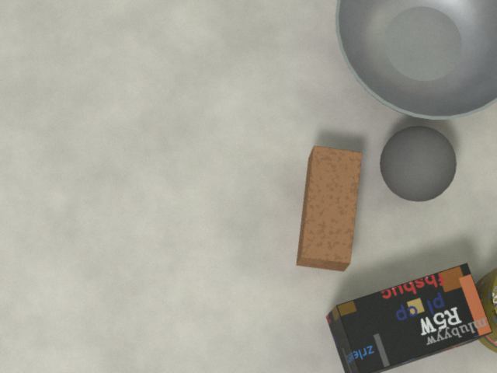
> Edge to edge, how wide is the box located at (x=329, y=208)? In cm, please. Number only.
5
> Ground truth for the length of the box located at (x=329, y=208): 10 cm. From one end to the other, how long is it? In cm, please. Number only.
10
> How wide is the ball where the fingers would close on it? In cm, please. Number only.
6
